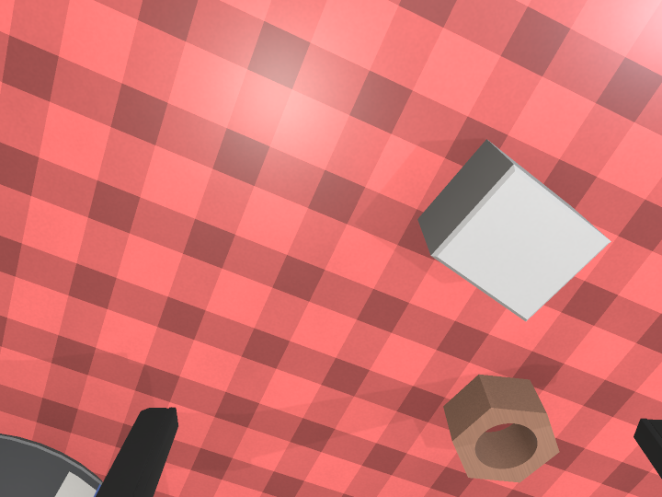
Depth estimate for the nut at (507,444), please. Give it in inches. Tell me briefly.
Roughly 5.9 in.
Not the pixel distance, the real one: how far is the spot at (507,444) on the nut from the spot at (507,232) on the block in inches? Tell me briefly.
roughly 3 in
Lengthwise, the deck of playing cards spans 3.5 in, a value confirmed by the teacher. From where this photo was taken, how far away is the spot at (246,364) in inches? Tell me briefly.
Around 5.7 in.
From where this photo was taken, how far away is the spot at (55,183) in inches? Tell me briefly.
The depth is 4.9 in.
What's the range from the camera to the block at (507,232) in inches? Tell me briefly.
It's 4.1 in away.
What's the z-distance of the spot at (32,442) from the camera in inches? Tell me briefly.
It's roughly 6.2 in from the lens.
